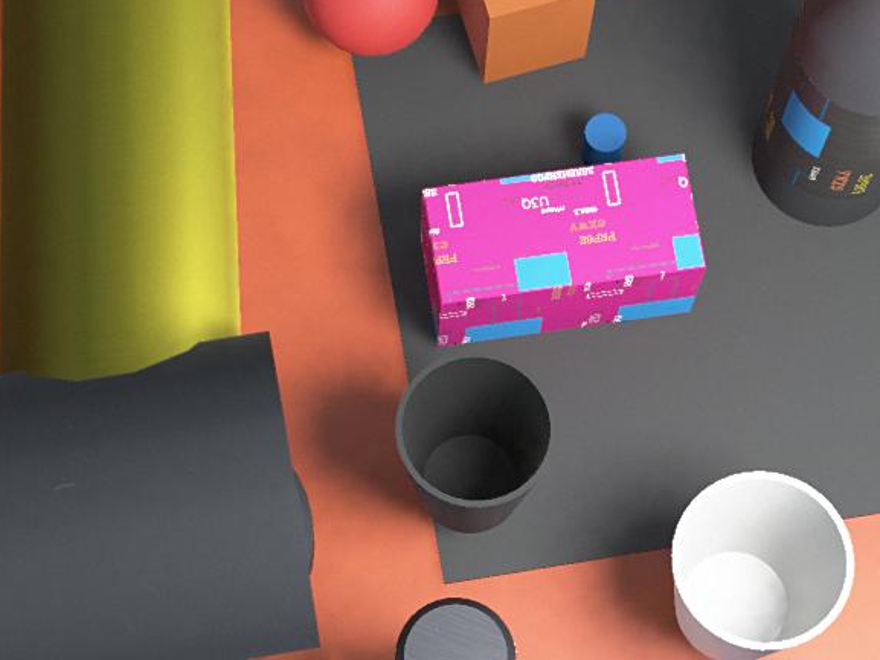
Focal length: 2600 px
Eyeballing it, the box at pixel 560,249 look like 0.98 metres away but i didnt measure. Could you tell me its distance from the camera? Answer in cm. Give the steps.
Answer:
True size ≈ 13.3 cm
Opposite edges: (426, 268), (698, 230)
Size in pixels = sqrt((698 - 426)^2 + (268 - 230)^2) = 275 px
Depth = focal length * true size / size in pixels = 2600 * 13.3 / 275 = 125.7 cm
